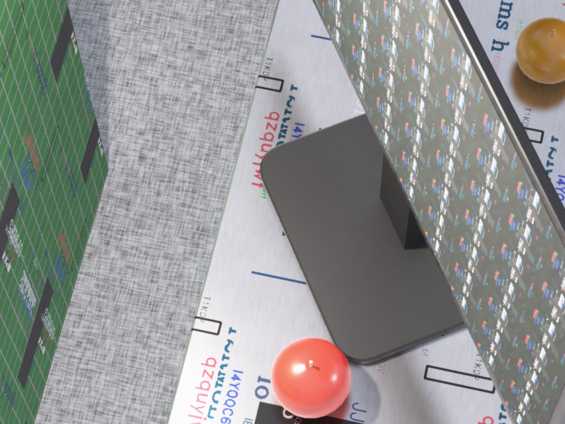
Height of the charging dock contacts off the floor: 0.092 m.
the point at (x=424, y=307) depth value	1.568 m
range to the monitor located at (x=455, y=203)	1.297 m
